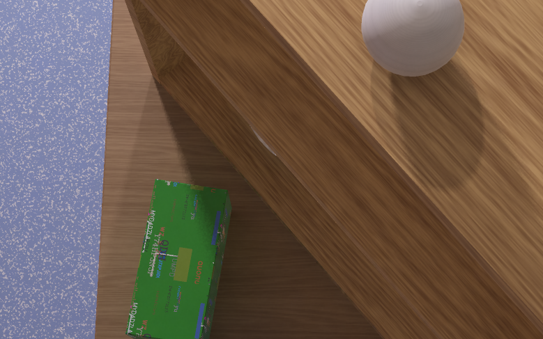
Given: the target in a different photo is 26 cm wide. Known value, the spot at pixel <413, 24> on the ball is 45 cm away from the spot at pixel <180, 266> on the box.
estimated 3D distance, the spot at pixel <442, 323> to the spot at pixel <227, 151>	33 cm
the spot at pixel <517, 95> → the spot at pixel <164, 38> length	46 cm
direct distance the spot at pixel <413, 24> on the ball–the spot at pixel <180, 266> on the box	45 cm
